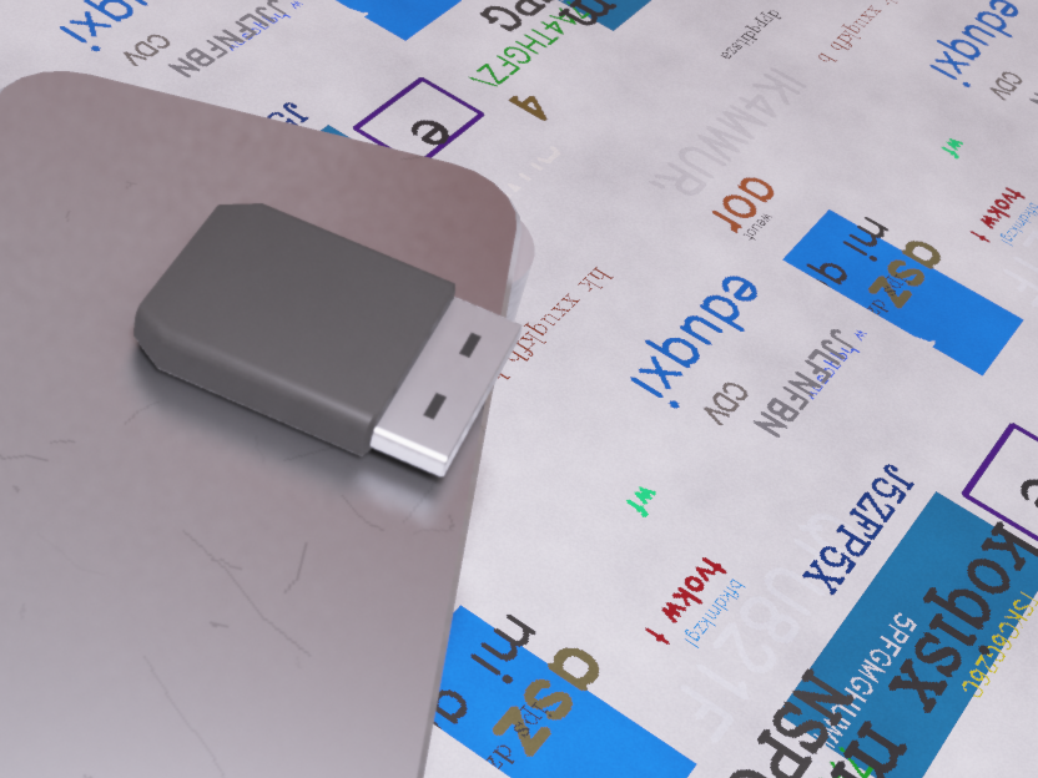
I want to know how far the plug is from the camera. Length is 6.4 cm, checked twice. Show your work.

Physical span = 6.4 cm (your figure)
Endpoints: (169, 266), (483, 402)
Span in the image = √((483 − 169)² + (402 − 266)²) = 342 px
Focal length ≈ 1980 px
Depth = focal length × physical span ÷ span in the image = 1980 × 6.4 ÷ 342 = 37.1 cm
